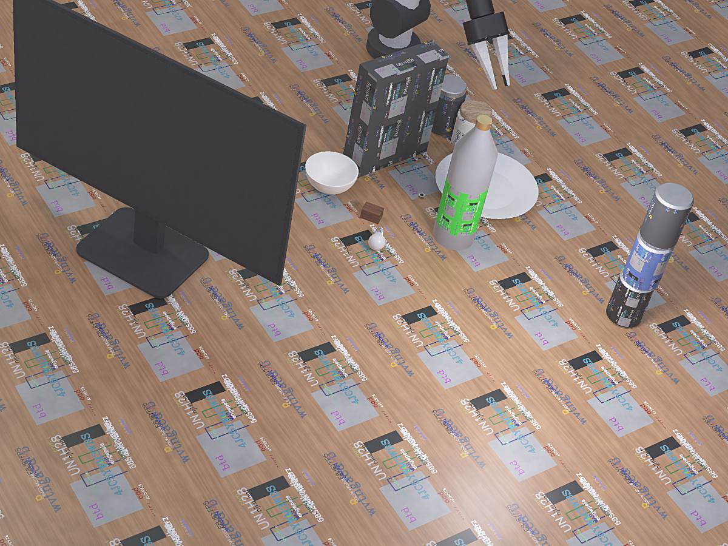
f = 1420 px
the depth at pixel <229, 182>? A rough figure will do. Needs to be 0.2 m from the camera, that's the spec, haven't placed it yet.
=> 2.5 m
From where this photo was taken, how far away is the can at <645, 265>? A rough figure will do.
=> 2.7 m
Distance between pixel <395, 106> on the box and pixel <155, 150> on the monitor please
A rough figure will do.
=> 0.6 m
